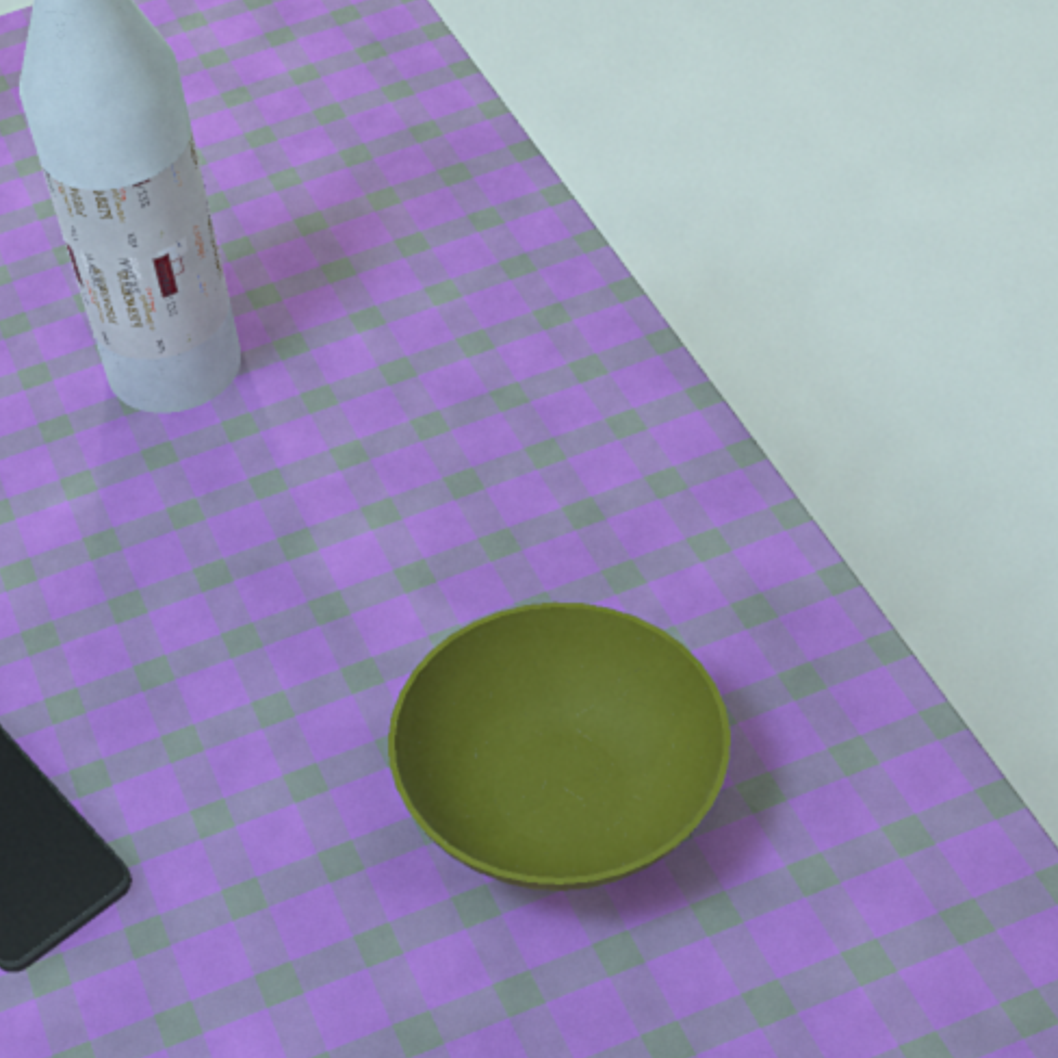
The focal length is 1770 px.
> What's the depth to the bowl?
approximately 81.1 centimetres
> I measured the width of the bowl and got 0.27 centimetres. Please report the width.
I think there's been a mix-up: it looks like 14.7 centimetres, not 0.27 centimetres.
